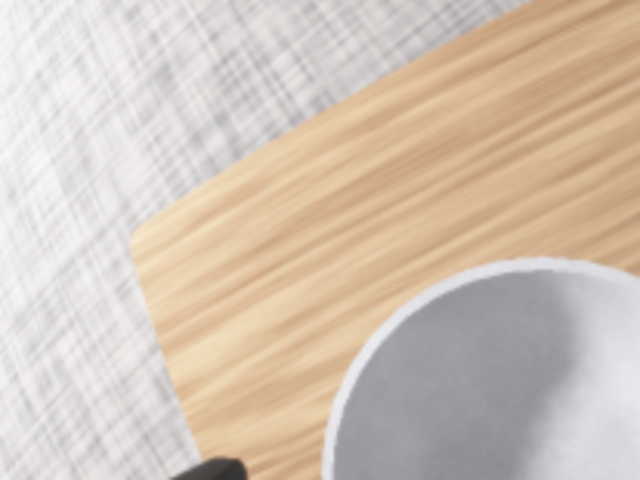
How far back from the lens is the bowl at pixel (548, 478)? 7.4 inches
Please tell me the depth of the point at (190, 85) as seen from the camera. 10.5 inches
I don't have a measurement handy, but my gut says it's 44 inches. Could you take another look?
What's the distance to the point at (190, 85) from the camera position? 10.5 inches
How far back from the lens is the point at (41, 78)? 12 inches
